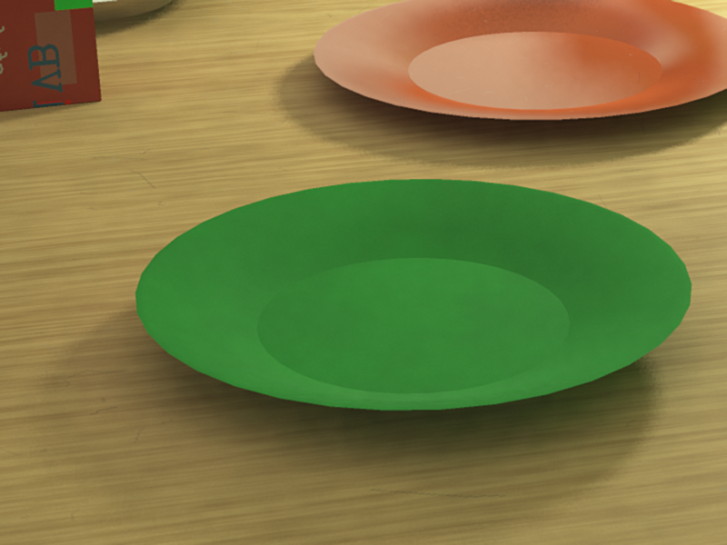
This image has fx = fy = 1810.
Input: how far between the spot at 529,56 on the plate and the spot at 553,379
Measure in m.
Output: around 0.403 m
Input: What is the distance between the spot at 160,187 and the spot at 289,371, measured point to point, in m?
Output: around 0.212 m
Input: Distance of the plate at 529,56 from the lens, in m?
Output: around 0.994 m
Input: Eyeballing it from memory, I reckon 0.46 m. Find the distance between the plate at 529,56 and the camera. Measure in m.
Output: around 0.994 m
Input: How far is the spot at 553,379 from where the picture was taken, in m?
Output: around 0.623 m
